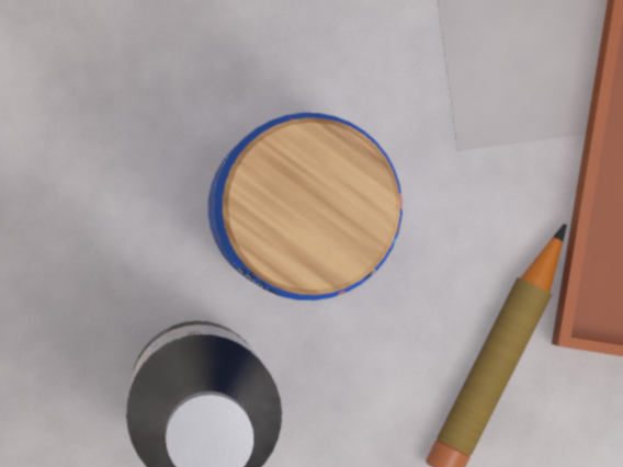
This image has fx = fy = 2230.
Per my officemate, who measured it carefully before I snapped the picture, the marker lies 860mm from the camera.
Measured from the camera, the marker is 860mm away.
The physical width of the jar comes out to 65mm.
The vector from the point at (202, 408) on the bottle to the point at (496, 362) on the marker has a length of 222mm.
